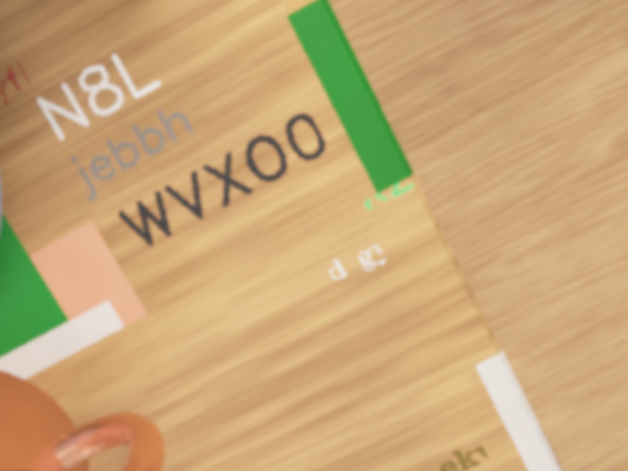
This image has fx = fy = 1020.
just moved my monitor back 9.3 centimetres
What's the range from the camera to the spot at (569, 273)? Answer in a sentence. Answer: The camera is separated from the spot at (569, 273) by 106 centimetres.
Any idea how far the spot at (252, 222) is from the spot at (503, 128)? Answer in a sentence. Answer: The direct distance between the spot at (252, 222) and the spot at (503, 128) works out to 72.9 centimetres.
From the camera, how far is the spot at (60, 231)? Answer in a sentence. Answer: The camera depth at the spot at (60, 231) is 31.2 centimetres.
